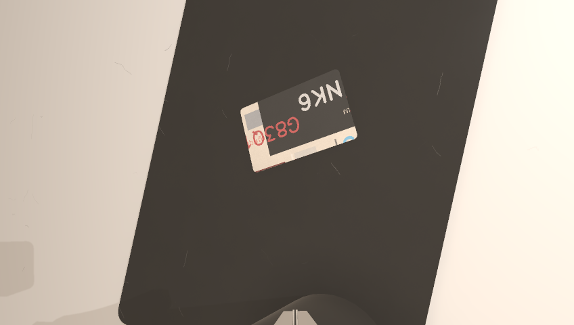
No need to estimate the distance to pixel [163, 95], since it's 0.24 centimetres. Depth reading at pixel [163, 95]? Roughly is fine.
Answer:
It looks closer to 36 centimetres, so I'd double-check that 0.24 centimetres.
